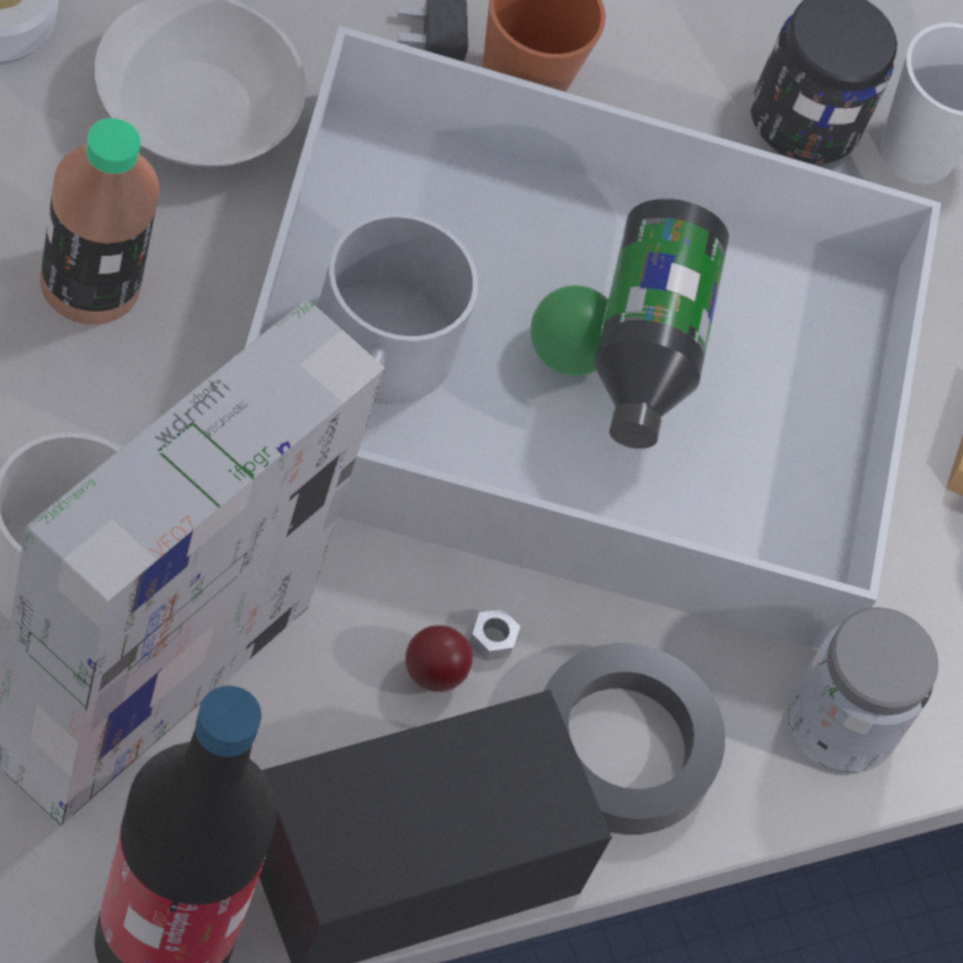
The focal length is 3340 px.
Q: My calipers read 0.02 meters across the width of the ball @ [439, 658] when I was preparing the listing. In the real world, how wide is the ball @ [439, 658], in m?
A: 0.02 m wide.
